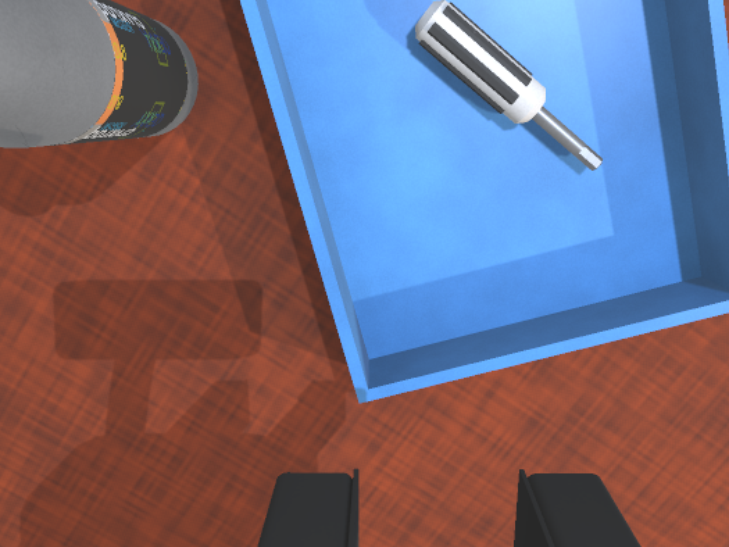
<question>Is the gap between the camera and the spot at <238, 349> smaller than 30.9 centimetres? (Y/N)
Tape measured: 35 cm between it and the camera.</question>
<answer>N</answer>
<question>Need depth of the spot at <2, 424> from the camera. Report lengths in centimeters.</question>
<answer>36.3 centimetres</answer>
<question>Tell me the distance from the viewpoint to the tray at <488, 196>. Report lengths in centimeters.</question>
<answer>32.4 centimetres</answer>
